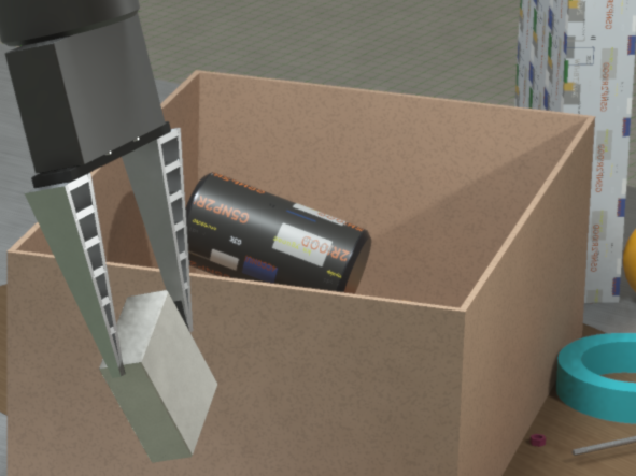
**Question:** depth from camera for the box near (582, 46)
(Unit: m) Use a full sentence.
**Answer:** Along the camera's viewing axis, the box near (582, 46) is 2.6 m out.

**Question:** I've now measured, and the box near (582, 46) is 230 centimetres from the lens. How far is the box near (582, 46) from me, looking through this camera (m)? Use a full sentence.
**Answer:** The box near (582, 46) sits 2.3 m from the camera.

